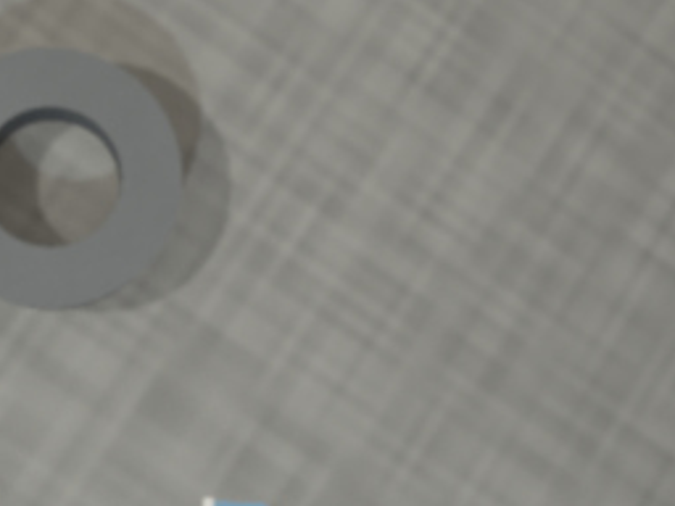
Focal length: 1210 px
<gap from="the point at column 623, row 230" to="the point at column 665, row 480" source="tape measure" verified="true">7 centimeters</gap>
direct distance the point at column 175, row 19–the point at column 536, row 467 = 16 centimeters
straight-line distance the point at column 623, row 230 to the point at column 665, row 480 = 7 centimeters
